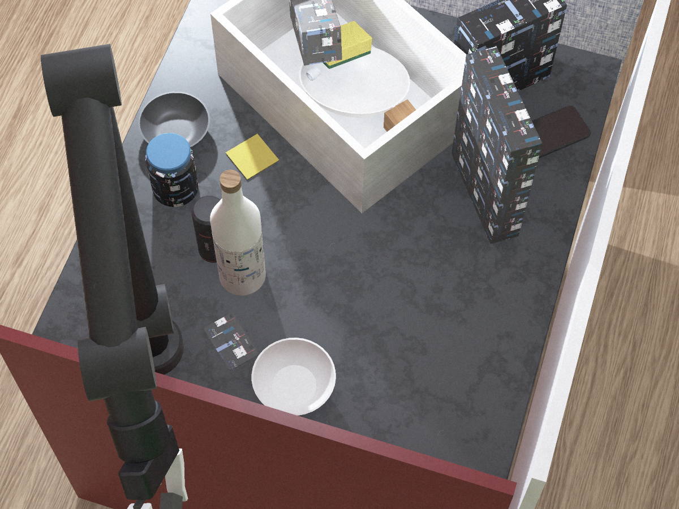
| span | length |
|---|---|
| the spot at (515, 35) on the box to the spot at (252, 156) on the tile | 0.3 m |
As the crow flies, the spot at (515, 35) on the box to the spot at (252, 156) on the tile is 0.3 m.
